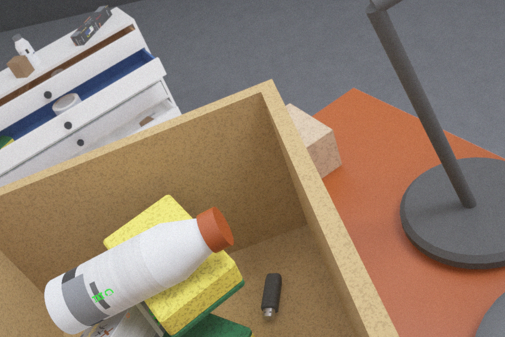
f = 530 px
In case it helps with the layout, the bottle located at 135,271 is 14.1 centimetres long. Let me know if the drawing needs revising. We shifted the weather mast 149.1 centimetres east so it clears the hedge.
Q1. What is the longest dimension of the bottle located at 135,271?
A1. According to the information above, 14.1 centimetres.

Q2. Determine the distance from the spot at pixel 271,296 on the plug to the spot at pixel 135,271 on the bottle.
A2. I get 16 centimetres.

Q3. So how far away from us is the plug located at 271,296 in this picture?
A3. 47.7 centimetres.

